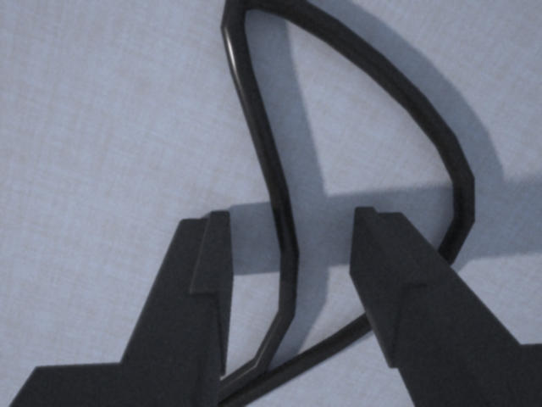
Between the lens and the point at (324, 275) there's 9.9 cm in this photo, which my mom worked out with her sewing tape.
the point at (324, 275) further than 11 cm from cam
no
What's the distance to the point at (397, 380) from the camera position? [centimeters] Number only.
11.5
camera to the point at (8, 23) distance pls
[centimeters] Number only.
7.3
